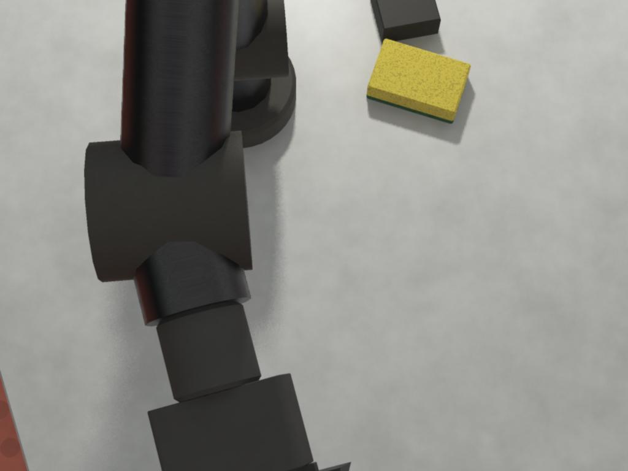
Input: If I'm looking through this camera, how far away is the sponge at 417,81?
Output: 118.2 cm.
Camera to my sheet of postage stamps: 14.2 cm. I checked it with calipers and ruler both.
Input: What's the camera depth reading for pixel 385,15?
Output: 120.1 cm.
